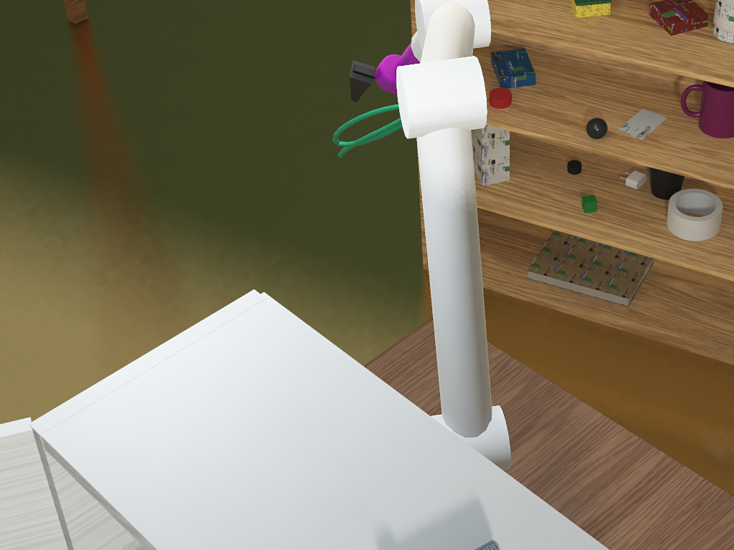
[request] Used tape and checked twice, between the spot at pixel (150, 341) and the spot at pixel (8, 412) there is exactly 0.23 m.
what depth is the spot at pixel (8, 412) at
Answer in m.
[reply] 2.1 m
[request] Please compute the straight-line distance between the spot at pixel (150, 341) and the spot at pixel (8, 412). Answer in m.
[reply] 0.23 m
